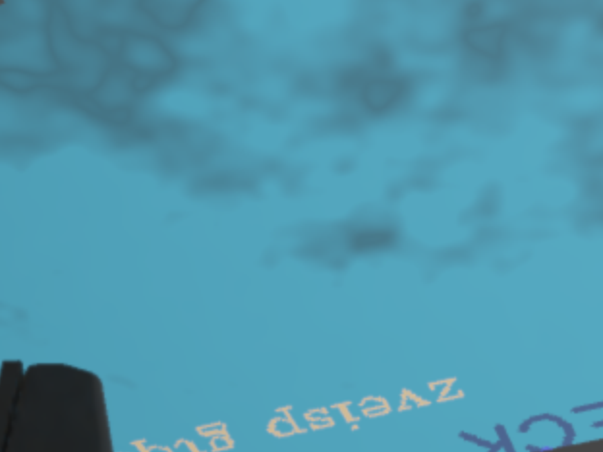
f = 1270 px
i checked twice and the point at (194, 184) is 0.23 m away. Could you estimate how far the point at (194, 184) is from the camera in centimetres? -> 23cm
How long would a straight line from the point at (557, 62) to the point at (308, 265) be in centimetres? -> ~6.4cm
